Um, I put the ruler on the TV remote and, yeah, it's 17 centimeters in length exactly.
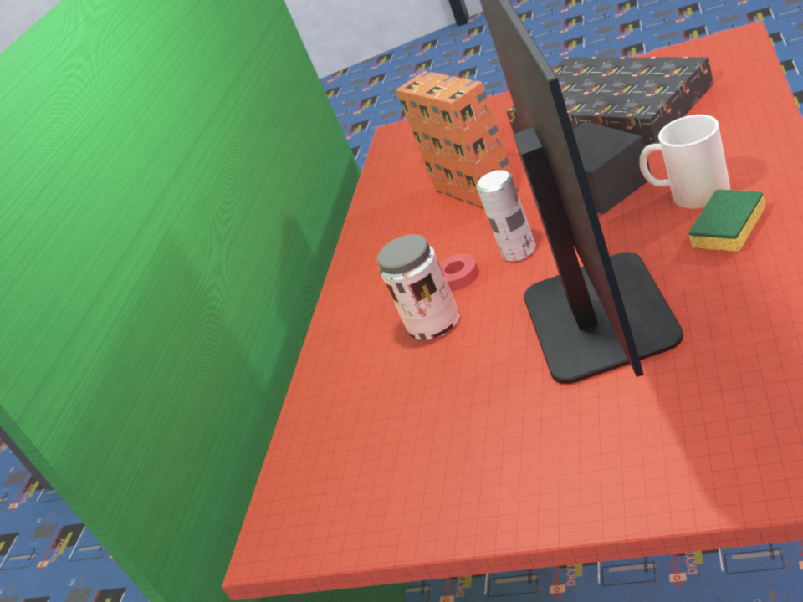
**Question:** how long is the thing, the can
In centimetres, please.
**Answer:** ~14 centimeters

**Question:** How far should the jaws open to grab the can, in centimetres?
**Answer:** ~5.2 centimeters

